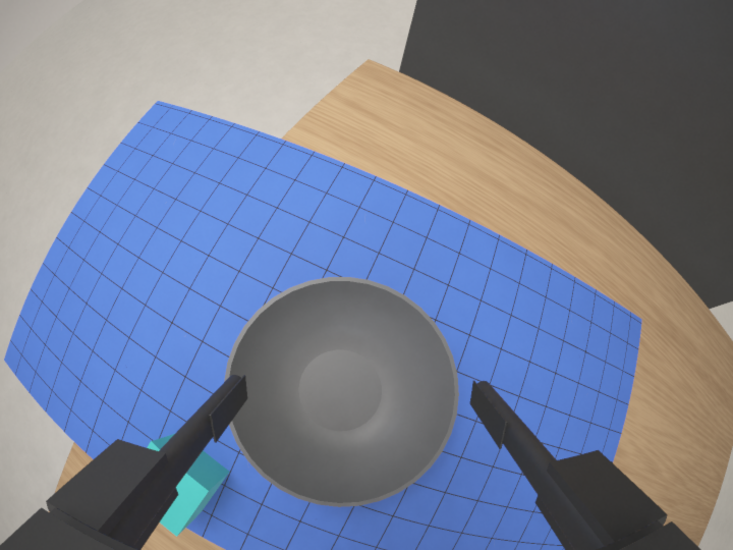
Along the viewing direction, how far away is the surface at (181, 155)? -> 11.4 inches.
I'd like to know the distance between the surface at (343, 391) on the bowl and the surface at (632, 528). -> 8.6 inches.
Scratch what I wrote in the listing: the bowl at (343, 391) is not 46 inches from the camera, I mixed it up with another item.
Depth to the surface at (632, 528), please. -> 1.4 inches.
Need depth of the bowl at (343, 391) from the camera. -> 9.4 inches.
